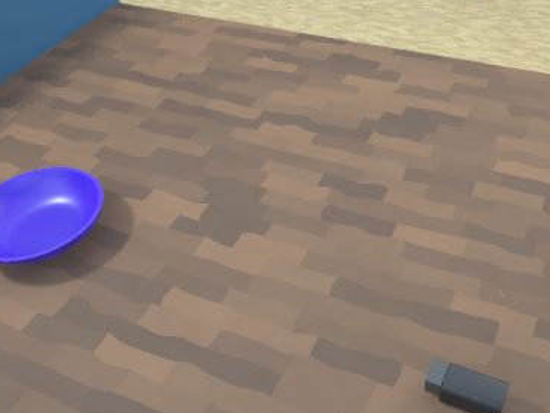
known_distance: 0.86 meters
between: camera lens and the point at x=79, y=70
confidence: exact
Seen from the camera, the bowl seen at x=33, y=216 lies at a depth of 0.634 meters.
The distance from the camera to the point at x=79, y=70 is 0.86 meters.
